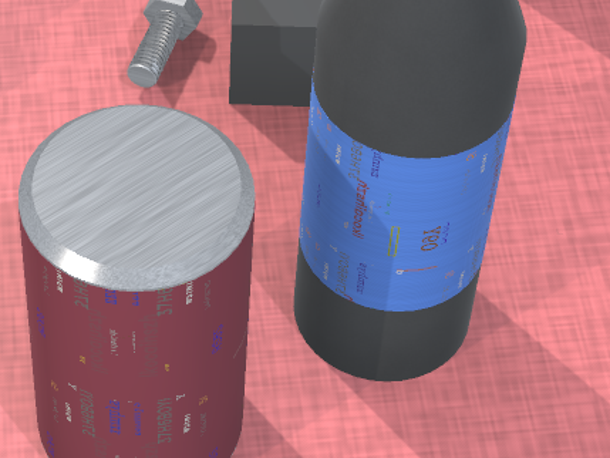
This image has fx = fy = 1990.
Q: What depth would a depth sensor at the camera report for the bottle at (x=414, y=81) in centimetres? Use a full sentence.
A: The distance between the lens and the bottle at (x=414, y=81) is 54.7 centimetres.
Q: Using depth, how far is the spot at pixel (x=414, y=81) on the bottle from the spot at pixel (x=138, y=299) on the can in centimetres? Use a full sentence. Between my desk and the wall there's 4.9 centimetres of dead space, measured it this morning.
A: A string stretched from the spot at pixel (x=414, y=81) on the bottle to the spot at pixel (x=138, y=299) on the can would measure 9.6 centimetres.
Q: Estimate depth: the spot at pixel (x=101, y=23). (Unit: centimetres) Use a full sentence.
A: The spot at pixel (x=101, y=23) is at a depth of 75.2 centimetres.
